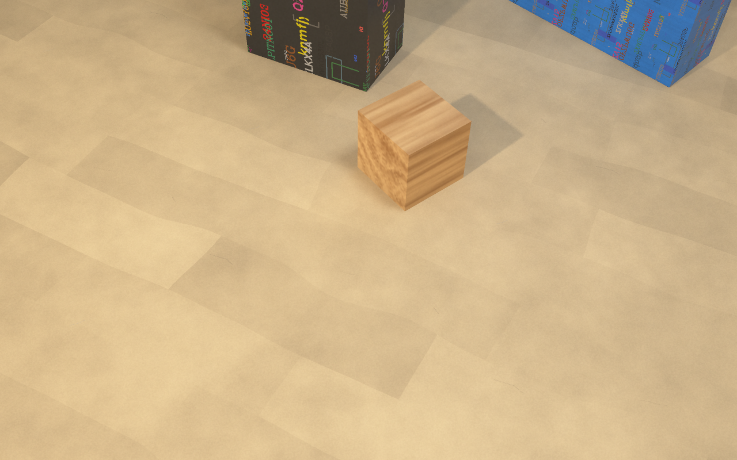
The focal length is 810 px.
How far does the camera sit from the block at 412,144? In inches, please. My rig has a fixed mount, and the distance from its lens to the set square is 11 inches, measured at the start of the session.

19.3 inches.

